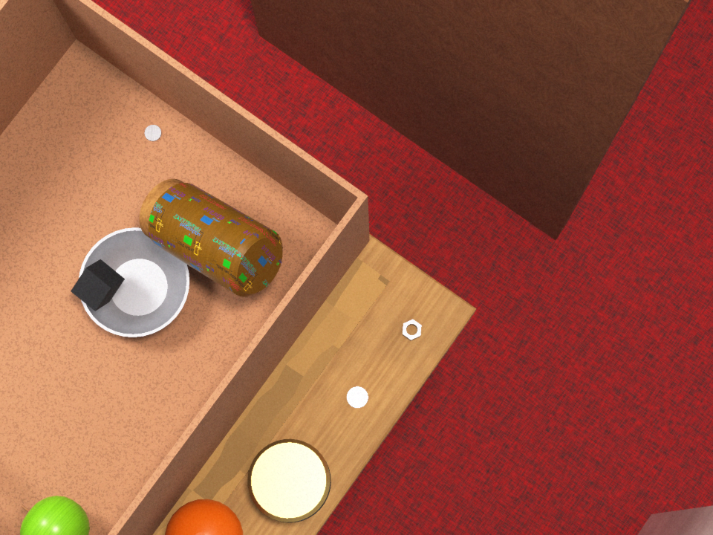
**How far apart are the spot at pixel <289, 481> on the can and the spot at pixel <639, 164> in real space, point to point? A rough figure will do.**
3 feet

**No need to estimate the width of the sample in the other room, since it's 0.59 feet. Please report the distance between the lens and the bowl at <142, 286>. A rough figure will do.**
6 feet

